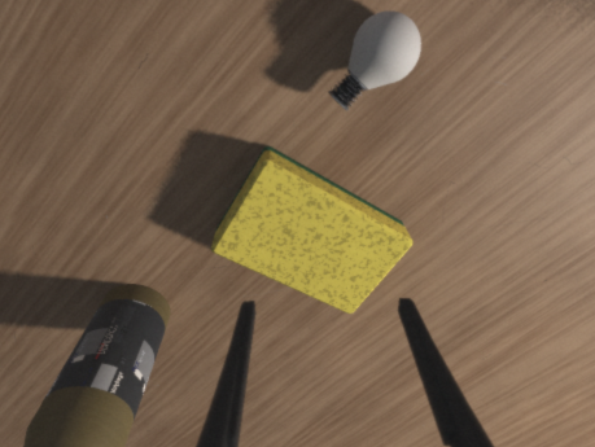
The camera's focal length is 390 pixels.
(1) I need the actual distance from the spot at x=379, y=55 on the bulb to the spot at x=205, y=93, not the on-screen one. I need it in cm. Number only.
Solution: 8.9
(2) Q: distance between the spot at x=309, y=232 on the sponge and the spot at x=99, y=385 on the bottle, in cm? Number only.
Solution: 12.8
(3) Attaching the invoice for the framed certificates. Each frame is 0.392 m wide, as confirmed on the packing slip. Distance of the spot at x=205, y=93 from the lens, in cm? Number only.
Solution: 20
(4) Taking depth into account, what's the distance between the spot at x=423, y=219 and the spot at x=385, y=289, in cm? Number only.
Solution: 5.8
